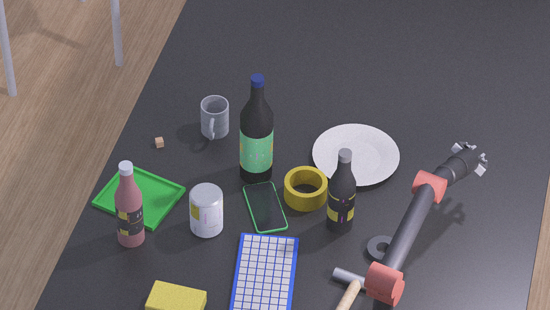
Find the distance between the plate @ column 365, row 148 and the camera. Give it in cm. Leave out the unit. 327
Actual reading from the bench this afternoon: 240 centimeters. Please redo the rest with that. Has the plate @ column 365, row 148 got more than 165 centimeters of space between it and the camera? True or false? true
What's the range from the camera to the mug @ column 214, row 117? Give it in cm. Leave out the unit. 237
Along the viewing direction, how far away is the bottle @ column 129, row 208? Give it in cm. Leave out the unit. 216
